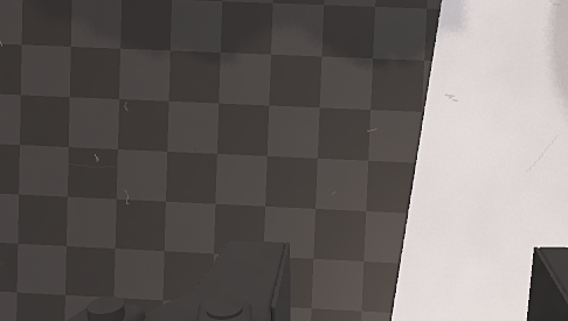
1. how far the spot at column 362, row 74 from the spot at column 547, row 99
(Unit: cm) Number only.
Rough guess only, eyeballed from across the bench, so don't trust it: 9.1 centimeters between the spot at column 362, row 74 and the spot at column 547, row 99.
6.8
